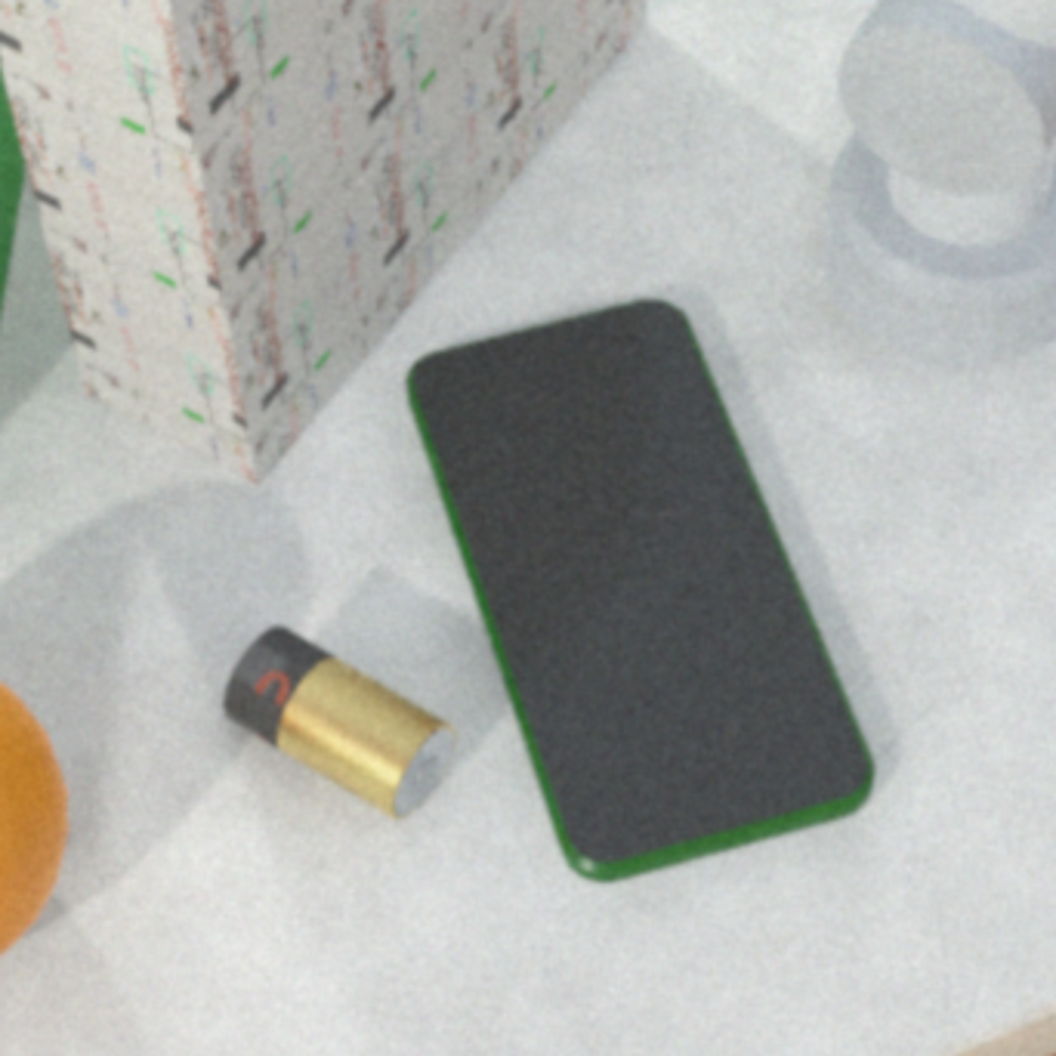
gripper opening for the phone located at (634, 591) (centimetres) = 8
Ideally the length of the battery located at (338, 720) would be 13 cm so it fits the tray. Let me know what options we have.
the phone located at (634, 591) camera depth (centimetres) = 72
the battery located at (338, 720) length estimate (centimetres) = 5
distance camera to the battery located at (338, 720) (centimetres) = 68
